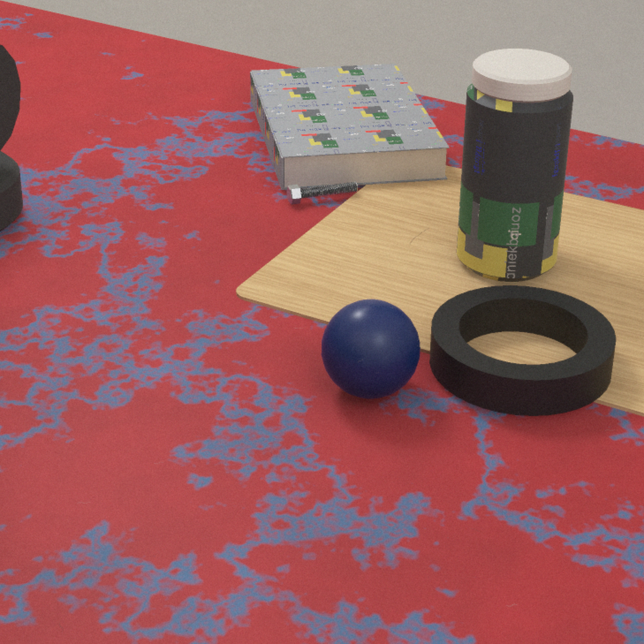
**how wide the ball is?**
roughly 5.5cm

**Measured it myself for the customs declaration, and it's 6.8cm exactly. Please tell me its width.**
6.8cm

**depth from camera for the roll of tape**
roughly 93.2cm

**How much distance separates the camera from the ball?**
roughly 92.4cm

